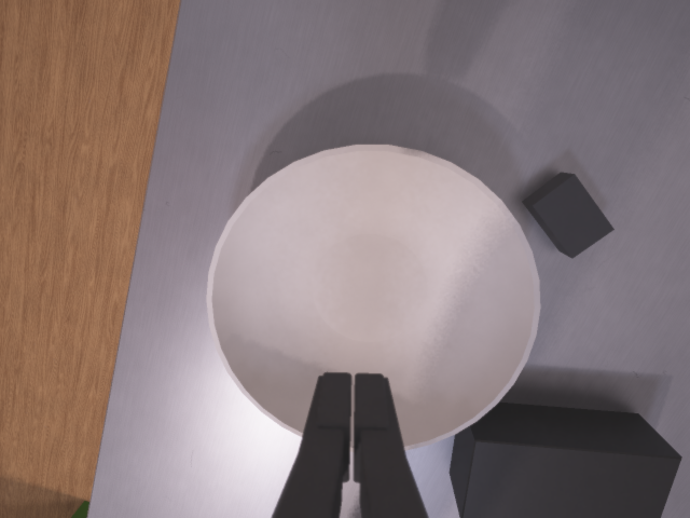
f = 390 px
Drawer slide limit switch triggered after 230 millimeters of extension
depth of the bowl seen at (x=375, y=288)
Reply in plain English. The depth at the bowl seen at (x=375, y=288) is 247 millimeters.
